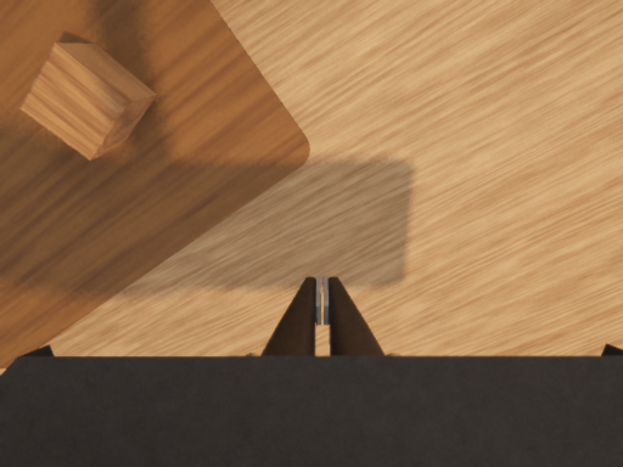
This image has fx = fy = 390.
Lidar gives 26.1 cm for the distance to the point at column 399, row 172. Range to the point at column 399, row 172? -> 26.1 cm.
